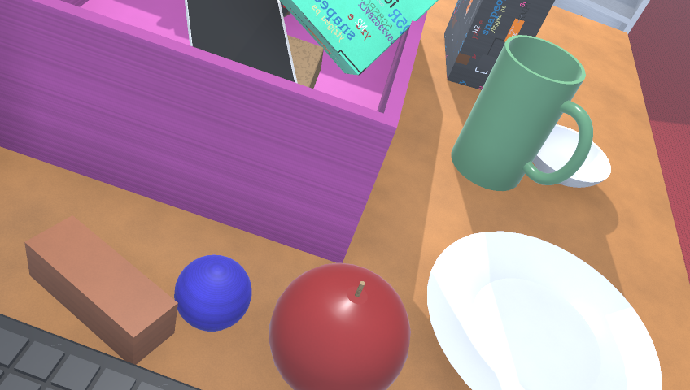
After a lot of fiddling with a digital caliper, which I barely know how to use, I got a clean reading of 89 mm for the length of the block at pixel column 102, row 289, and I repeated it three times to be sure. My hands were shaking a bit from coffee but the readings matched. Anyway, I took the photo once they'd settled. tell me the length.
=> 89 mm
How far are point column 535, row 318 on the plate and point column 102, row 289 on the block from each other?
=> 277 mm
